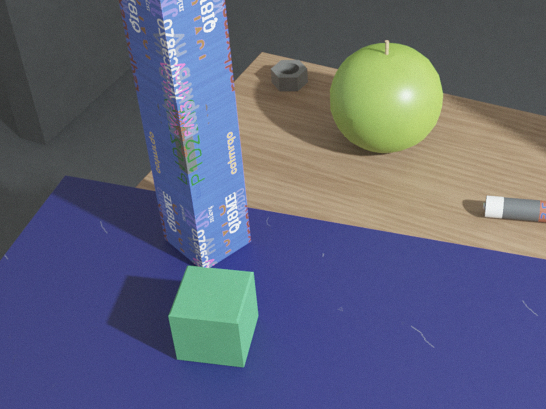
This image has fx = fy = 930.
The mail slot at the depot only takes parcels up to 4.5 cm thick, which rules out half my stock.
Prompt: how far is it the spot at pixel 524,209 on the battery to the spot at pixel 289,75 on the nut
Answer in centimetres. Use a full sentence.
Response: The direct distance between the spot at pixel 524,209 on the battery and the spot at pixel 289,75 on the nut works out to 22.8 cm.

